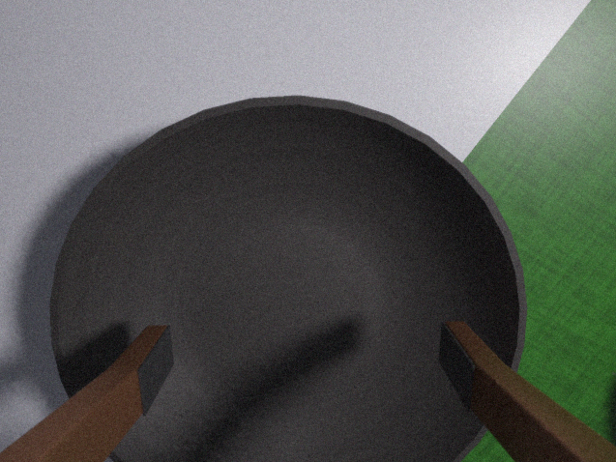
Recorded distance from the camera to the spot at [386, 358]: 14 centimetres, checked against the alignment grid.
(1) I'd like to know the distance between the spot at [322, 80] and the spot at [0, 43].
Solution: 9.3 centimetres
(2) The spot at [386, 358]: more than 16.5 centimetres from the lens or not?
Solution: no
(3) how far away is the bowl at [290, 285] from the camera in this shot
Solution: 13.3 centimetres
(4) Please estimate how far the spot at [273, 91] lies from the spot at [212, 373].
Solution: 9.6 centimetres
